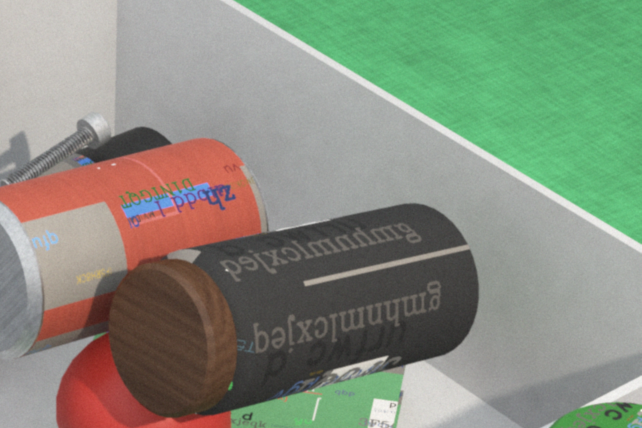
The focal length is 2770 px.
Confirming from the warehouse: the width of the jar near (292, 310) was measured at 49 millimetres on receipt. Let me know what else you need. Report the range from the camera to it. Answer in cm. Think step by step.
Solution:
Real size = 4.9 cm (as stated)
Edges: (273, 231), (314, 388)
Apparent size = sqrt((314 - 273)**2 + (388 - 231)**2) = 162 px
Depth = focal length * real size / apparent size = 2770 * 4.9 / 162 = 83.8 cm
